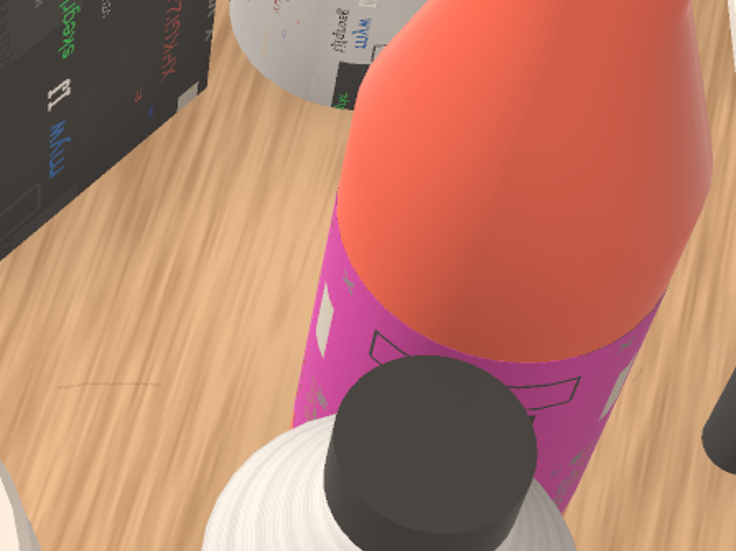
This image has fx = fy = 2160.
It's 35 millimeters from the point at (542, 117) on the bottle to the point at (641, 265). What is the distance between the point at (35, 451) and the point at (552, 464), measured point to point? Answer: 125 millimeters
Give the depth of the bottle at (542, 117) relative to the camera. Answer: 321 millimeters
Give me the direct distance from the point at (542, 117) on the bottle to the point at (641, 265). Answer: 35 millimeters
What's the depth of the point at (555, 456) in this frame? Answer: 391 millimeters
